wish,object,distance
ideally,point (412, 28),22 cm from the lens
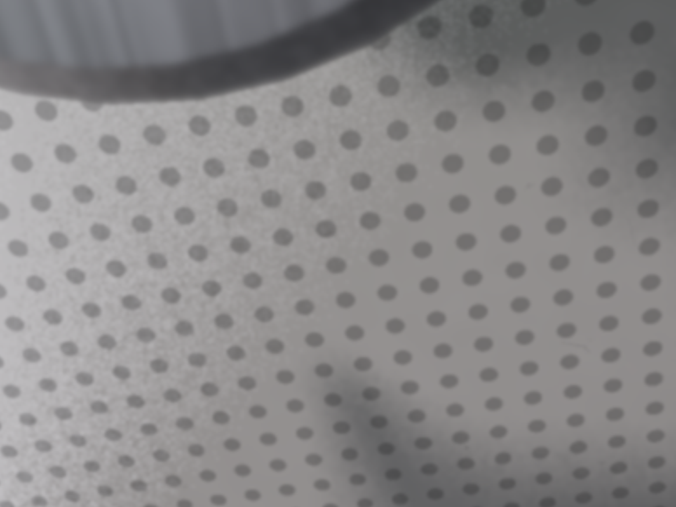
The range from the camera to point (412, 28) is 17.9 cm.
